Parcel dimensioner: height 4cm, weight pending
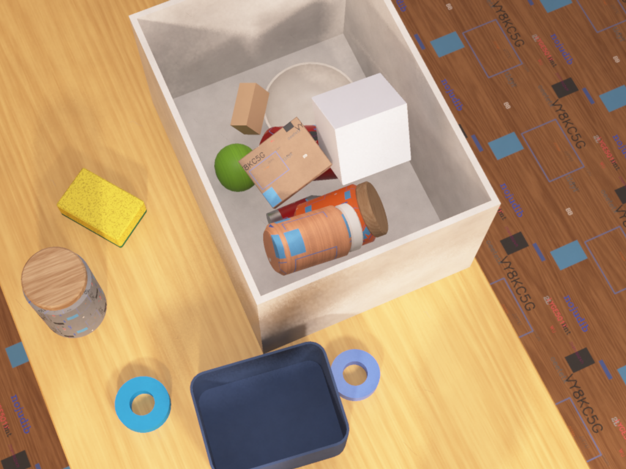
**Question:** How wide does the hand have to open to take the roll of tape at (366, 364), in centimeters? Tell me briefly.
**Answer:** Around 5.8cm, I'd say.

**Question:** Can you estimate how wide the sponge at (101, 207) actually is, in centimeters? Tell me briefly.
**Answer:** About 6.9cm.

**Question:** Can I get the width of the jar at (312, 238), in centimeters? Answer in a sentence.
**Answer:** It's about 6.2cm across.

